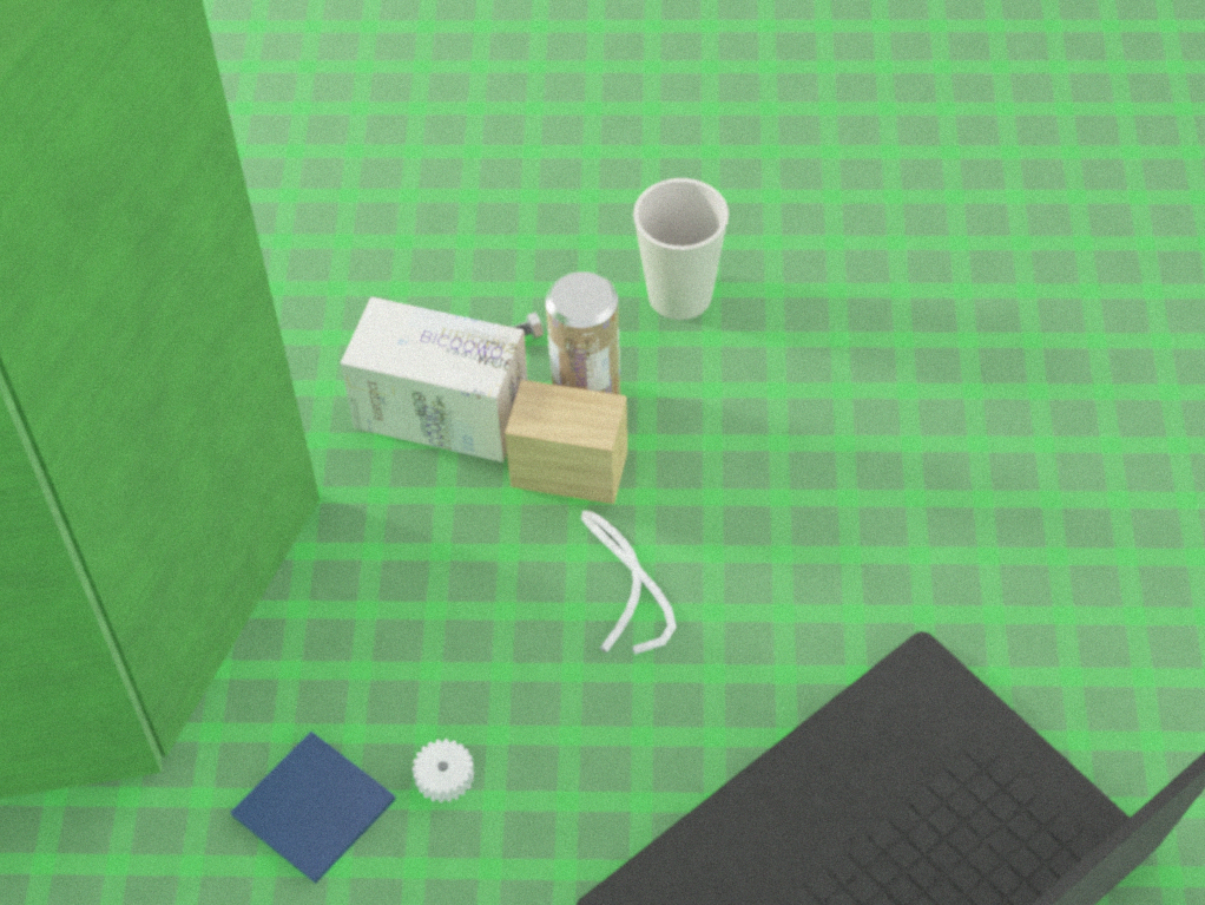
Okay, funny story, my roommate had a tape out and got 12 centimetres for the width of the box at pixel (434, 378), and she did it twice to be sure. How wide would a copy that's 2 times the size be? 24 centimetres
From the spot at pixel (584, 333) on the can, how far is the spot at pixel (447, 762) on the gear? 30 centimetres
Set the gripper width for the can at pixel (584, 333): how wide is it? 5 centimetres
